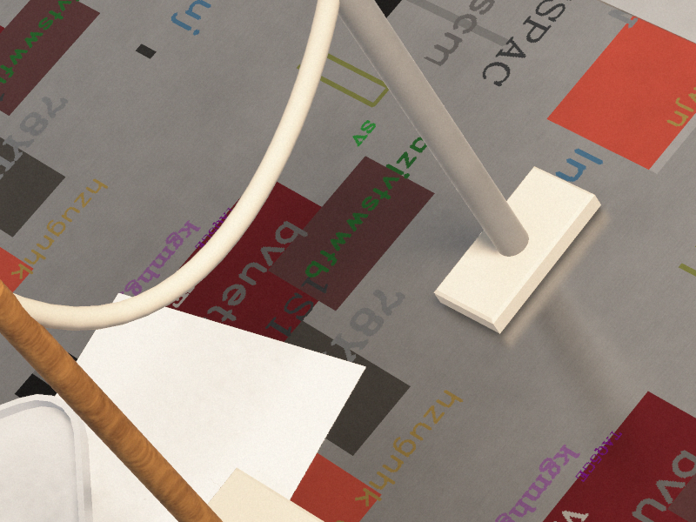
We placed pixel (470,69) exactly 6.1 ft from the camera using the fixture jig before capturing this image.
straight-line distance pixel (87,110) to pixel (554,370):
1.5 ft
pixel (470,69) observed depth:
6.1 ft
